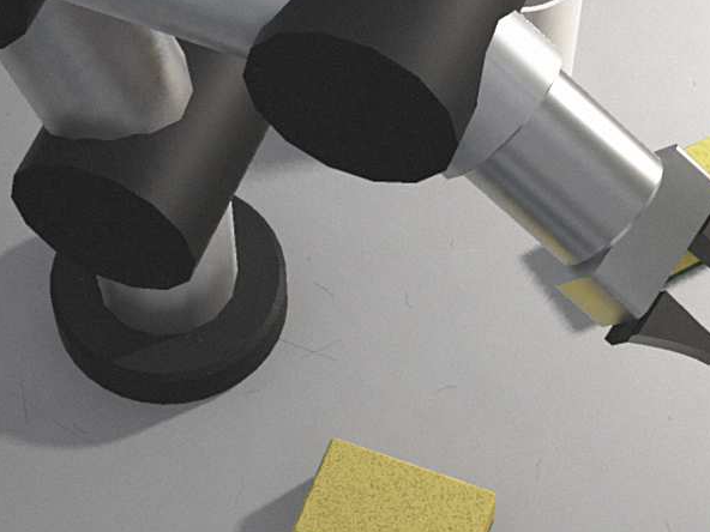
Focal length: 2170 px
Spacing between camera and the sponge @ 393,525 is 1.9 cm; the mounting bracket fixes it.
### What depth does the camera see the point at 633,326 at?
Approximately 105 cm

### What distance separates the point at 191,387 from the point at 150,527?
Approximately 8 cm

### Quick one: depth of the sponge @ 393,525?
1.9 cm can't be right. It looks like about 119 cm.

